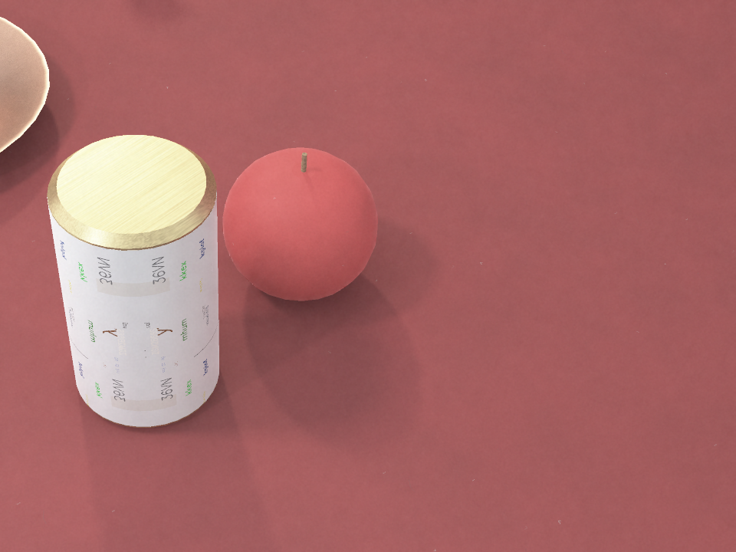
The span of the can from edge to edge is 6.3 centimetres.
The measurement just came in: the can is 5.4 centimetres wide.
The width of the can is 5.4 centimetres.
